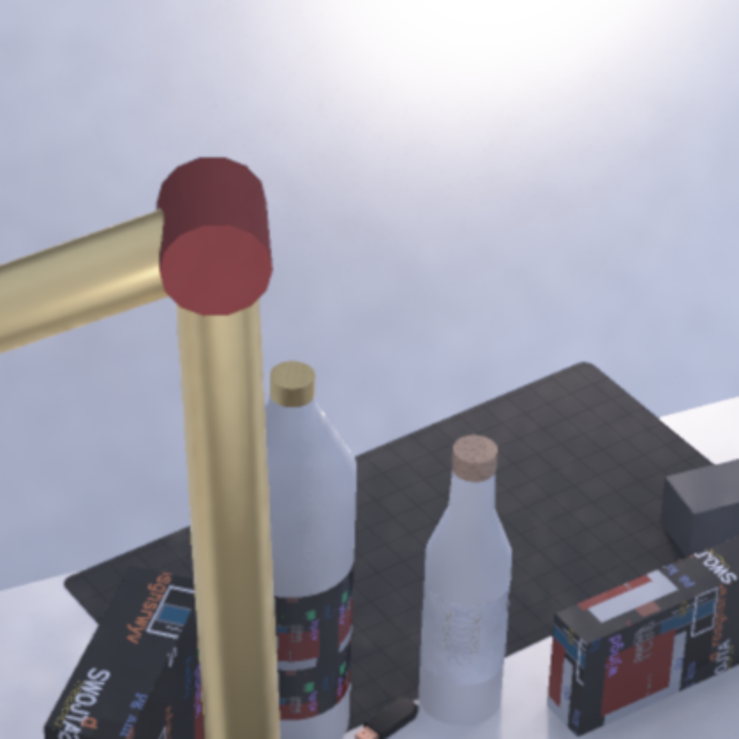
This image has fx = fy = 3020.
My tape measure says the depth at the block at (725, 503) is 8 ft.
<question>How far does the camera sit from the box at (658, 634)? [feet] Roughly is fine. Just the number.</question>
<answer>7</answer>
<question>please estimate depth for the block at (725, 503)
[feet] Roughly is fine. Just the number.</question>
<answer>8</answer>
